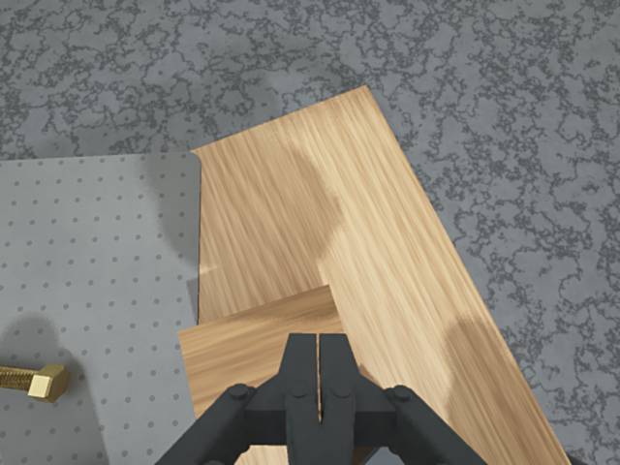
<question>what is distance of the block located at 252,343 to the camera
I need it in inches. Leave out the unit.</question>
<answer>6.1</answer>
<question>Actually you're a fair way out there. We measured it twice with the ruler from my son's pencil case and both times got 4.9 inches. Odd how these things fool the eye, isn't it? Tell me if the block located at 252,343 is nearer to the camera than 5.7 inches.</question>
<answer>Yep</answer>
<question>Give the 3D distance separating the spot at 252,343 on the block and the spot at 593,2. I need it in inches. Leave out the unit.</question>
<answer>60.3</answer>
